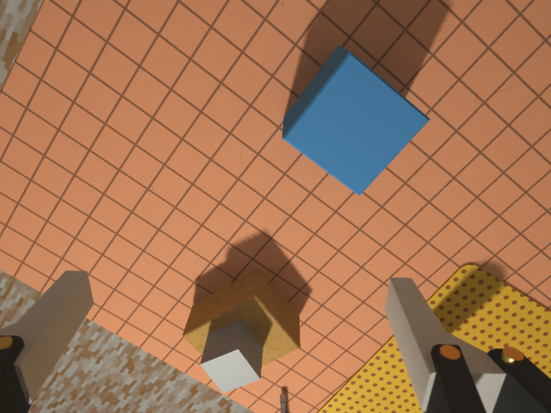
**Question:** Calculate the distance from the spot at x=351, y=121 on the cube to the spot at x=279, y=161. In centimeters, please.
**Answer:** ~7.3 cm

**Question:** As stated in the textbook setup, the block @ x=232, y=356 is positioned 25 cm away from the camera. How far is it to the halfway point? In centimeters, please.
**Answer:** 12.5 cm

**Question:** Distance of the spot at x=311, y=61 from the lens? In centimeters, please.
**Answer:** ~23.7 cm

